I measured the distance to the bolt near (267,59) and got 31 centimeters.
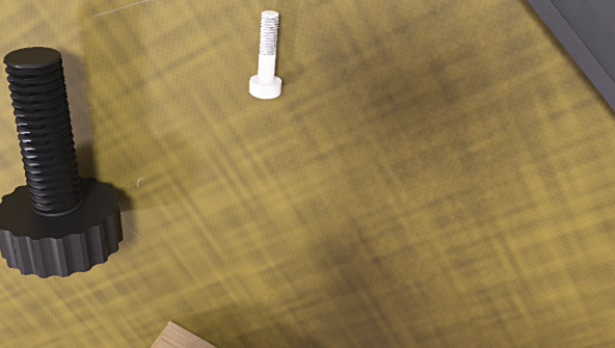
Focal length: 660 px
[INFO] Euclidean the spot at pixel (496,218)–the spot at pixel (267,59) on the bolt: 14 centimeters
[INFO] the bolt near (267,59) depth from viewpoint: 31 centimeters
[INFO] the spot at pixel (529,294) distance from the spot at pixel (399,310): 7 centimeters
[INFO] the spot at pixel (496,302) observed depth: 37 centimeters
